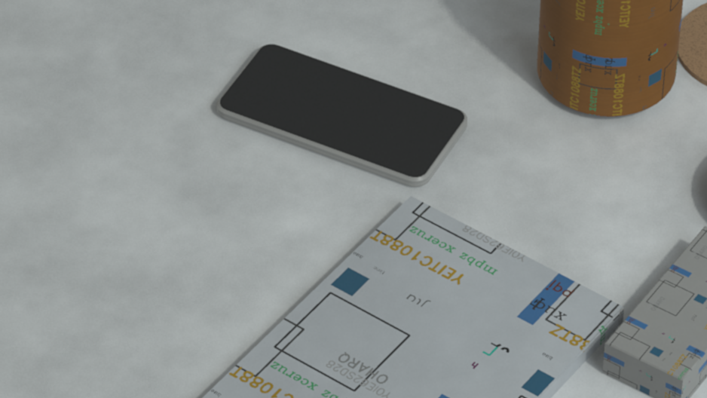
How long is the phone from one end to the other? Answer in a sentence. Along its longest axis, the phone measures 0.5 feet.
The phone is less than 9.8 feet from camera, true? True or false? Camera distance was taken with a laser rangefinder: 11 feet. false
